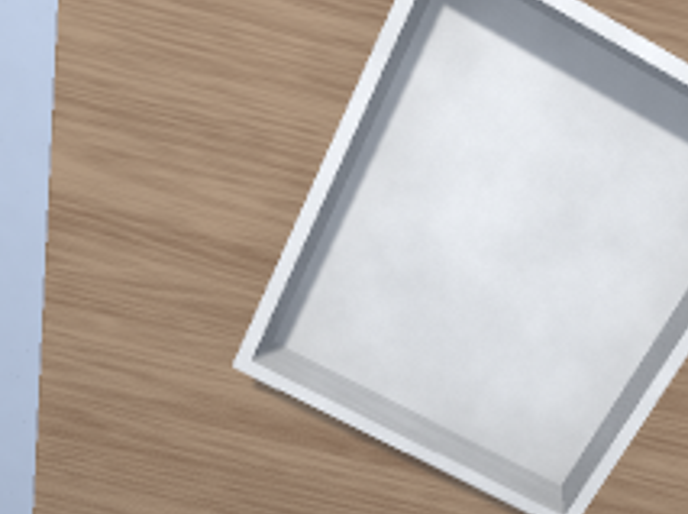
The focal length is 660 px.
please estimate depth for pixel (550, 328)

Roughly 32.8 centimeters

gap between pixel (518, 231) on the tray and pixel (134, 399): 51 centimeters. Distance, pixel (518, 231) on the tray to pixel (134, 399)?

51 centimeters

